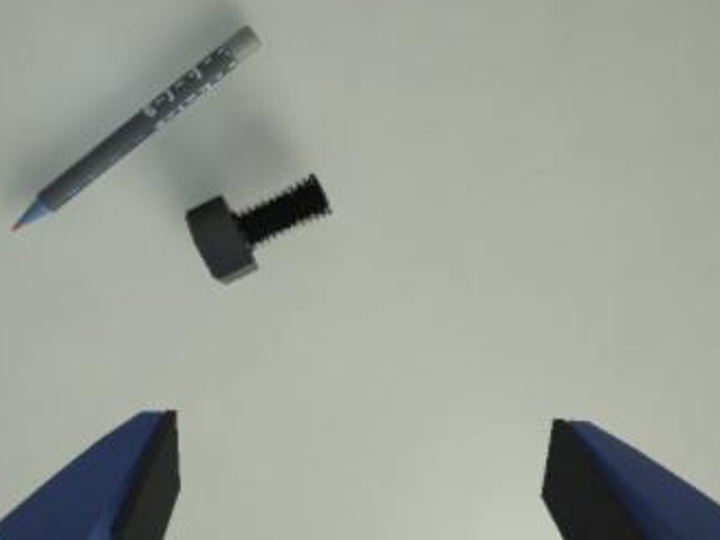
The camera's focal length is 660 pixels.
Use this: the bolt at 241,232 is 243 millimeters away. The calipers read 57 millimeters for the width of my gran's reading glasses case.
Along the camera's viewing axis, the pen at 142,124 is 236 millimeters out.
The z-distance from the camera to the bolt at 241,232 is 243 millimeters.
